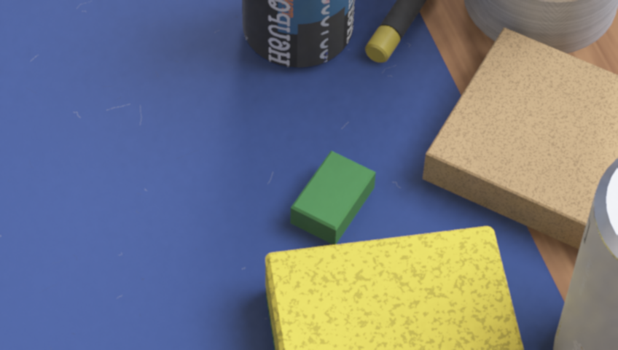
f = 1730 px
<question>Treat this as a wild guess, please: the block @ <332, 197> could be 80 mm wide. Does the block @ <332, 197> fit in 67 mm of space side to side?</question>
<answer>yes</answer>
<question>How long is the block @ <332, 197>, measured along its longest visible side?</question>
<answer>38 mm</answer>
